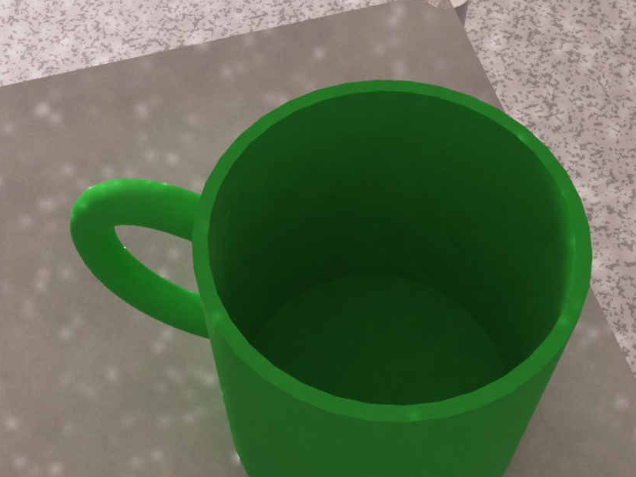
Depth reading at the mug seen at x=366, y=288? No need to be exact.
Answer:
Roughly 27 cm.
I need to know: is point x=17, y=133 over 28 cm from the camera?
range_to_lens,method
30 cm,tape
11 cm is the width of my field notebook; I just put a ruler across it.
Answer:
Yes.
